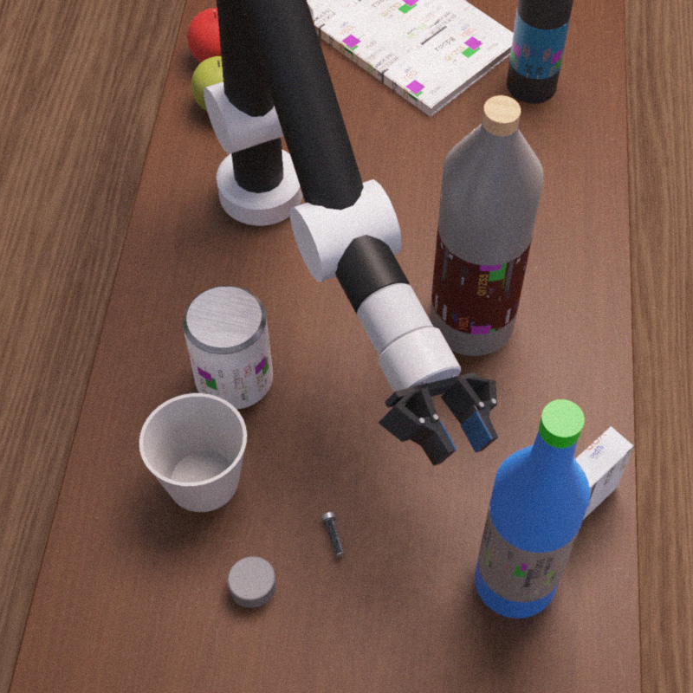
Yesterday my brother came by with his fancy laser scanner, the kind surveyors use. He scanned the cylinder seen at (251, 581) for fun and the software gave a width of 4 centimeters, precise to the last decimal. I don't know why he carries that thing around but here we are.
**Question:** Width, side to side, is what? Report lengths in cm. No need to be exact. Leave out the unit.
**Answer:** 4

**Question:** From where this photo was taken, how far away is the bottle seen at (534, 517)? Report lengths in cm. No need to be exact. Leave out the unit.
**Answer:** 93

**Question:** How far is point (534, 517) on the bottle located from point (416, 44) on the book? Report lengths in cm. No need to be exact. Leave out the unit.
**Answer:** 72

